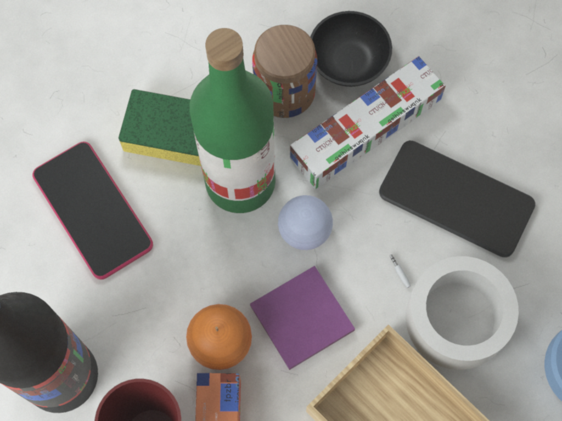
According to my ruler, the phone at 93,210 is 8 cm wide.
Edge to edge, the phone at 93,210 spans 8 cm.
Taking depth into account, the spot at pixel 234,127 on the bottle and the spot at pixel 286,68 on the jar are 18 cm apart.
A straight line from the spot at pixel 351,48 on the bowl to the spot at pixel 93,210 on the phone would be 38 cm long.
